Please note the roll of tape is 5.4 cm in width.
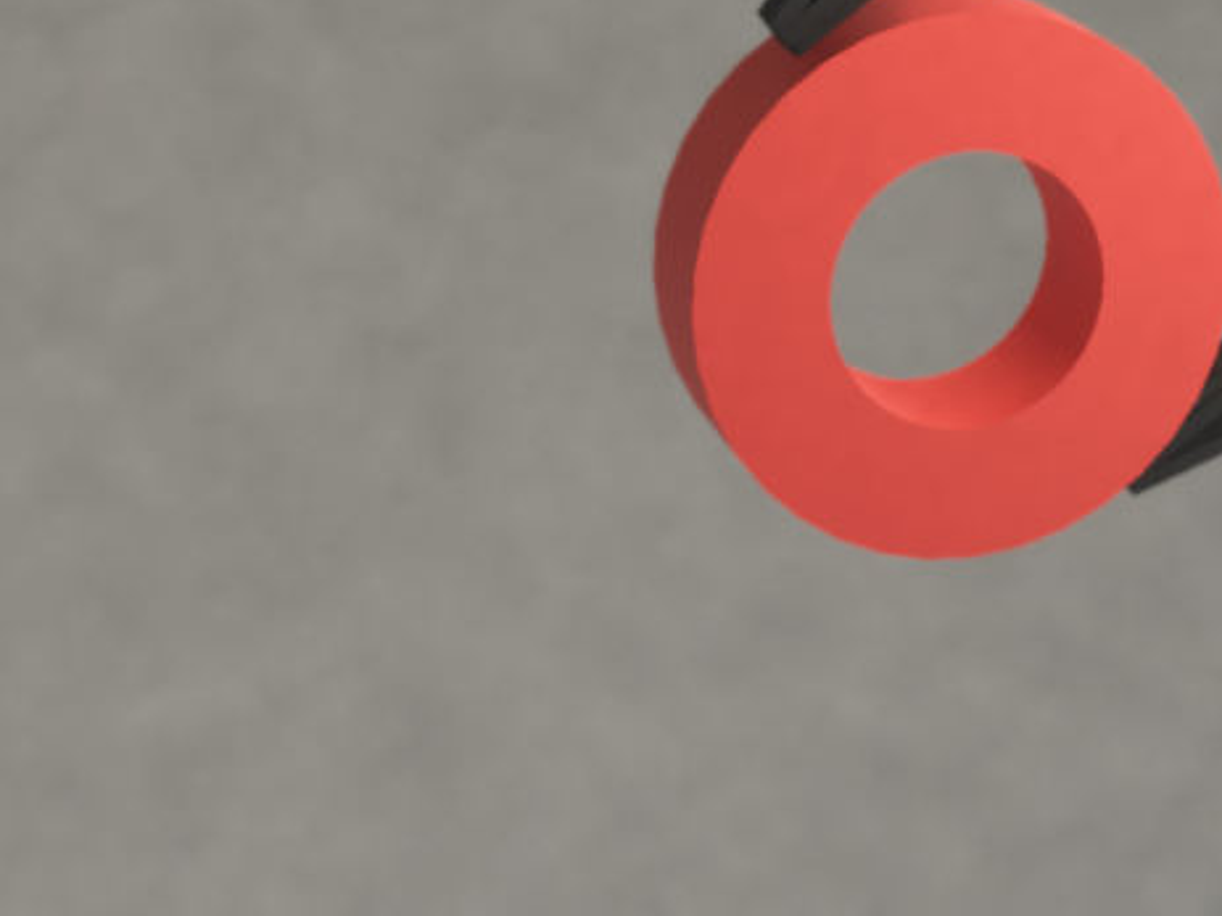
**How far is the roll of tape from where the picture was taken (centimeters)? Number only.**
29.1

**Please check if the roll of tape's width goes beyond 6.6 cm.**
no

